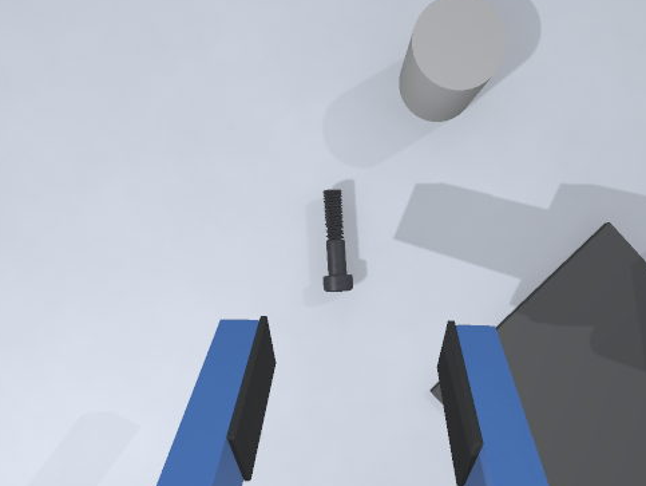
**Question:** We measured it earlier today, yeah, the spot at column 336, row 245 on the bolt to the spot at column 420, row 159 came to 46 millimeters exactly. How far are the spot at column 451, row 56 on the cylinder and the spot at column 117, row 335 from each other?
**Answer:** 150 millimeters

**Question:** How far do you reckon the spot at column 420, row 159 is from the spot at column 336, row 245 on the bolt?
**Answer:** 46 millimeters

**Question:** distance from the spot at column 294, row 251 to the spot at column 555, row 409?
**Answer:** 116 millimeters

